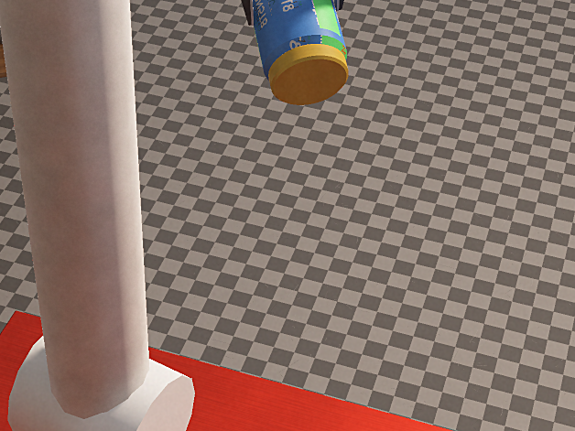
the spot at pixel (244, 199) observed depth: 249 cm.
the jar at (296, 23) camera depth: 99 cm.
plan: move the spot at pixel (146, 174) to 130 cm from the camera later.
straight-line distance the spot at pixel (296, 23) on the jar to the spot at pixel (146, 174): 157 cm.
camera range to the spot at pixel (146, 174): 253 cm.
